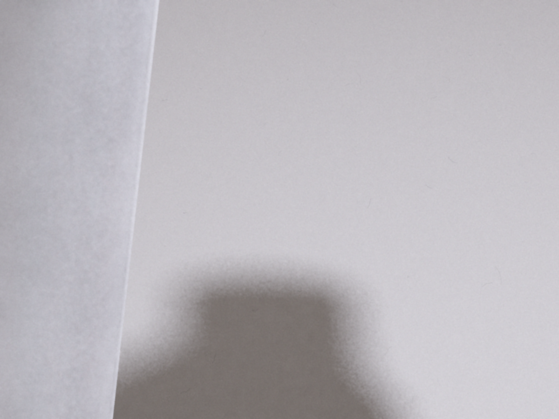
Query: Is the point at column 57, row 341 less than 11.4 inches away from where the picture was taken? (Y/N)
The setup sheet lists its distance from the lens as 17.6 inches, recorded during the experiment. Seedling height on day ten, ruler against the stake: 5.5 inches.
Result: N
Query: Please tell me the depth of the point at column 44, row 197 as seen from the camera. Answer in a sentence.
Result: The depth is 15.9 inches.
